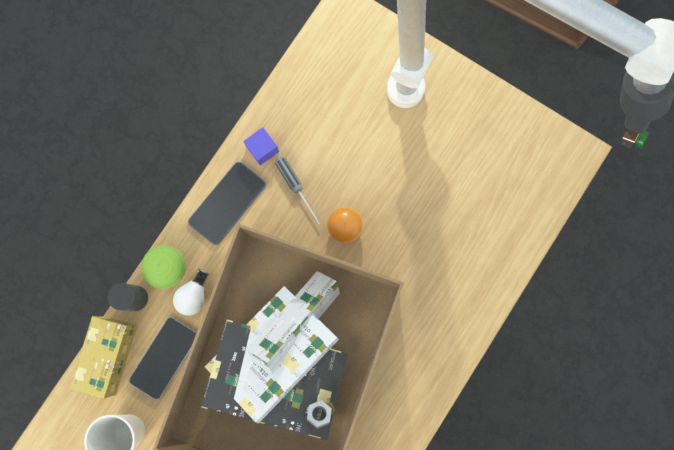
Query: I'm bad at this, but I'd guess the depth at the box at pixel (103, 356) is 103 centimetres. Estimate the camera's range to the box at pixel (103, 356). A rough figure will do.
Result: 128 centimetres.
